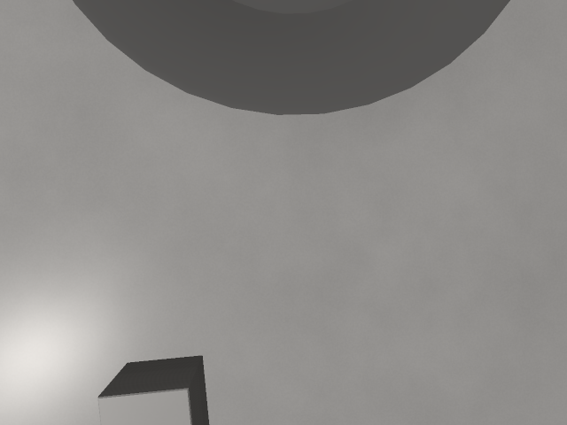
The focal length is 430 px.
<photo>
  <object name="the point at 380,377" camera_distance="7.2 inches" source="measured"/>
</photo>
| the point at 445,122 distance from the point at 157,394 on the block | 6 inches |
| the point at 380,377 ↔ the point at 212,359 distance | 2.8 inches |
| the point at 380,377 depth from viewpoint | 7.2 inches |
